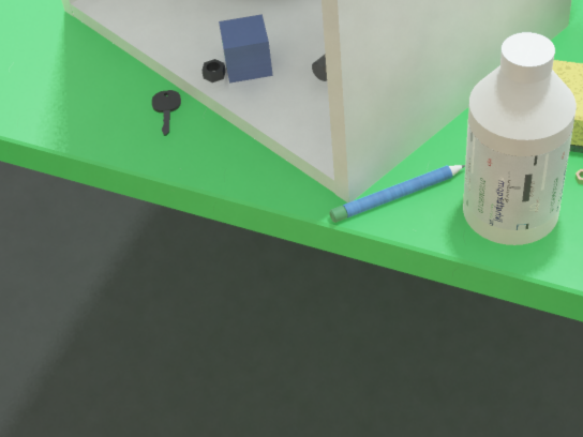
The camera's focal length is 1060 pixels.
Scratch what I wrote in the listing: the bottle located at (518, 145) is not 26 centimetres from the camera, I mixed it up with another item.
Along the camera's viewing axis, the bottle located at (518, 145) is 62.1 centimetres out.
